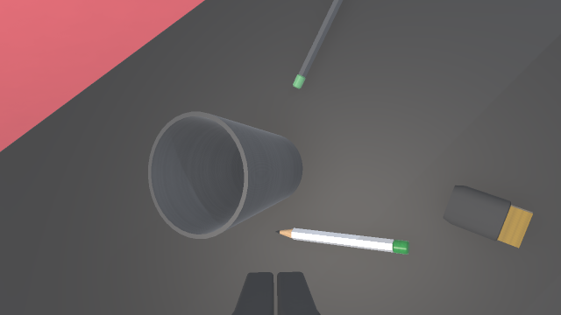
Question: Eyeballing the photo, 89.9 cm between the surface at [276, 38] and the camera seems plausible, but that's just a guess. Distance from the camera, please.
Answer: 35.9 cm

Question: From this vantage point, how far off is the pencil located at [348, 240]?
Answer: 32.4 cm

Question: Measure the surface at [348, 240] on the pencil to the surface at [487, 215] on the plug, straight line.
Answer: 10 cm

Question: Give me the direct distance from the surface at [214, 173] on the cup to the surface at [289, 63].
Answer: 11.2 cm

